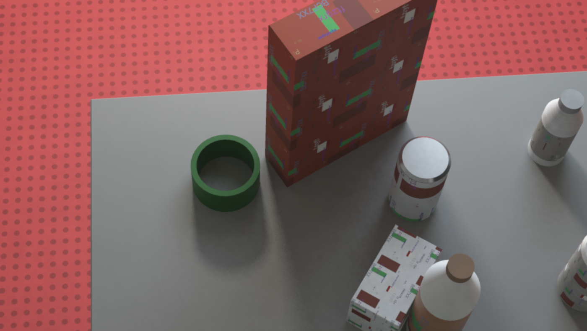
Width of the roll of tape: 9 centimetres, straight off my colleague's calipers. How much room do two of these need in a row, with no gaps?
18 centimetres
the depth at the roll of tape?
145 centimetres
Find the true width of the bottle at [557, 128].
5 centimetres
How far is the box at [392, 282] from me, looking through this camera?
131 centimetres
